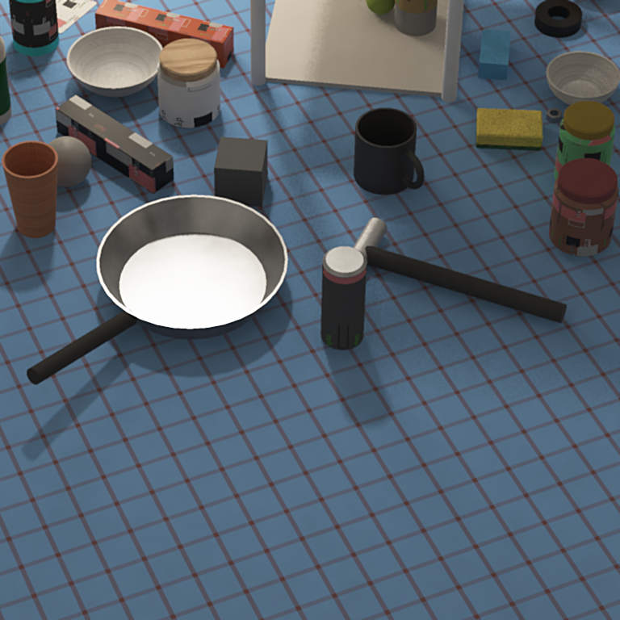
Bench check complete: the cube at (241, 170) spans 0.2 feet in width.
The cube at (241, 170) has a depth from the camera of 8.3 feet.
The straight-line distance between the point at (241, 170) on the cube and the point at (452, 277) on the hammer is 0.9 feet.
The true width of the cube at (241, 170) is 0.2 feet.
